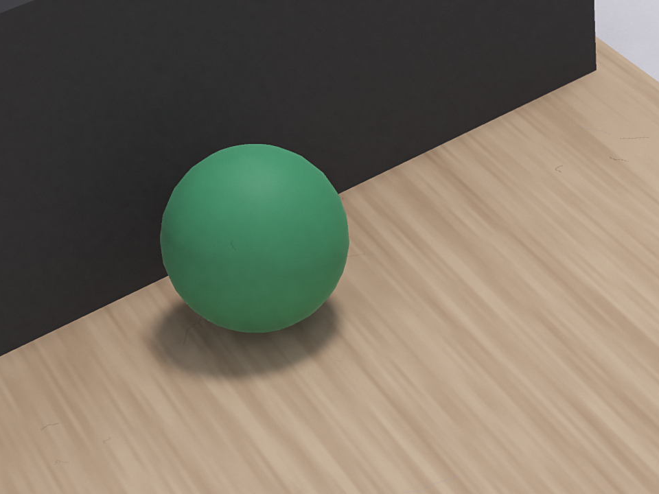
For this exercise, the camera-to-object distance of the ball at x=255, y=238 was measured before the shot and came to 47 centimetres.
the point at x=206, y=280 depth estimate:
47.4 centimetres.
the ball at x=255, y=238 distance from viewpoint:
47 centimetres.
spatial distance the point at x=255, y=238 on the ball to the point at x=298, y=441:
4.3 centimetres.
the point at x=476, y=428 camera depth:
45.6 centimetres.
